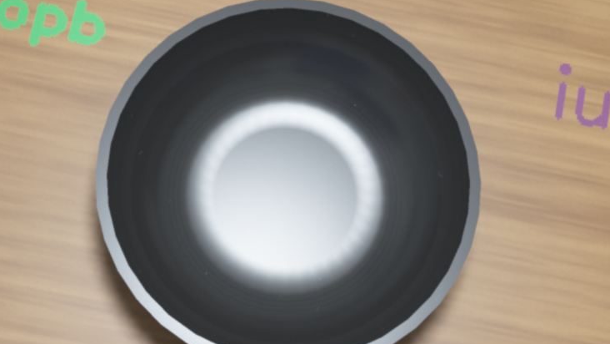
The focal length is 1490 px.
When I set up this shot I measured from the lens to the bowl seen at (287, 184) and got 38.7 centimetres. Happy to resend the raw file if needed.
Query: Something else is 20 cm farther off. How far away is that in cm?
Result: That comes to 58.7 cm.
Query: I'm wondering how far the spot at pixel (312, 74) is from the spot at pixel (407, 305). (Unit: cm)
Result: Straight line: 6.7 cm.
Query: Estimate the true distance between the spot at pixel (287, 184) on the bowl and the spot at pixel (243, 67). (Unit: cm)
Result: It comes to 3.3 cm.
